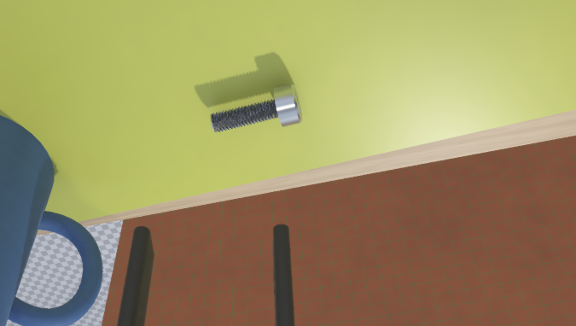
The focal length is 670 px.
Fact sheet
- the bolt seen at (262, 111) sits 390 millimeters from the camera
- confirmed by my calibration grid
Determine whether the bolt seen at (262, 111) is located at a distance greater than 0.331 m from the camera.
Yes
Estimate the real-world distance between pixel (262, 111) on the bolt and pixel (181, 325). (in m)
Around 0.527 m
